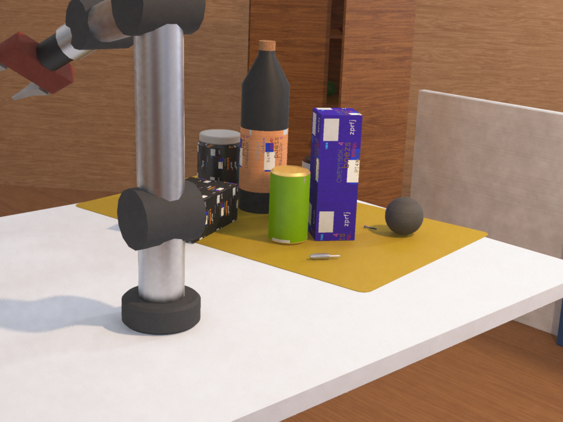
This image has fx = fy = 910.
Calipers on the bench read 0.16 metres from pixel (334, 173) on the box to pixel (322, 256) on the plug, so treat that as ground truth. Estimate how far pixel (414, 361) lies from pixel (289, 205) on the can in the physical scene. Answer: About 0.437 metres
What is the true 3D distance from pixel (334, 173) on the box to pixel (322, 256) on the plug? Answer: 0.16 metres
